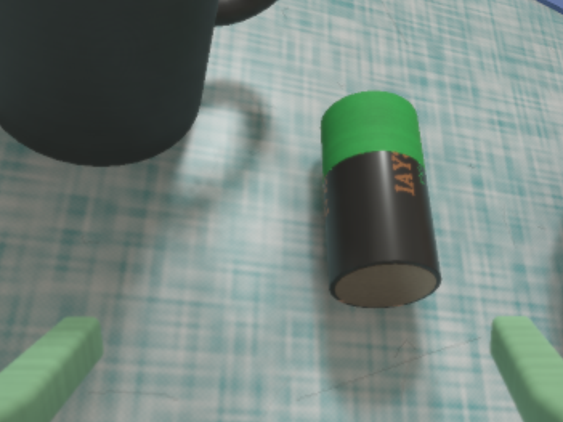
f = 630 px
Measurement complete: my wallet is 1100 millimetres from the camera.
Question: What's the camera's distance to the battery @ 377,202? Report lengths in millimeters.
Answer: 177 millimetres.

